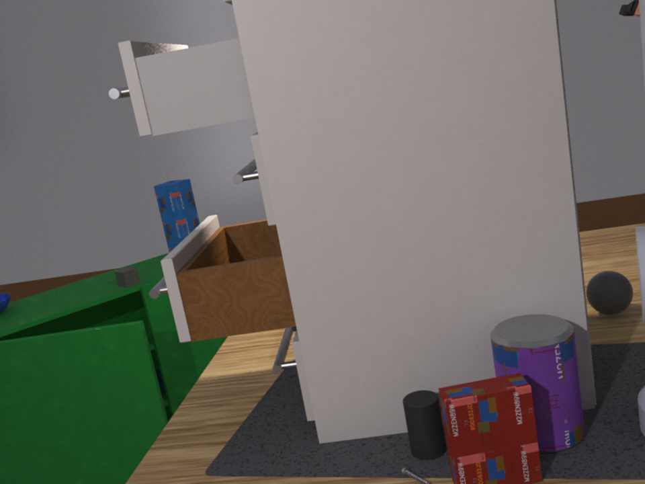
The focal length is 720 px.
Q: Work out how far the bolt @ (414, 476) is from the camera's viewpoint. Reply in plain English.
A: Along the camera's viewing axis, the bolt @ (414, 476) is 65.1 cm out.
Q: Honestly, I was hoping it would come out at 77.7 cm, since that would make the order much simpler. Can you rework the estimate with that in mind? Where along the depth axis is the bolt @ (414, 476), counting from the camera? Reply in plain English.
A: The distance from the camera to the bolt @ (414, 476) is 65.1 cm.
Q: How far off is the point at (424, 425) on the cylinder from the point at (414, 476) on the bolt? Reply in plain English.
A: As the crow flies, the point at (414, 476) on the bolt to the point at (424, 425) on the cylinder is 4.7 cm.
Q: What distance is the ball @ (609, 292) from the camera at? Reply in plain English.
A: The range from the camera to the ball @ (609, 292) is 91 cm.
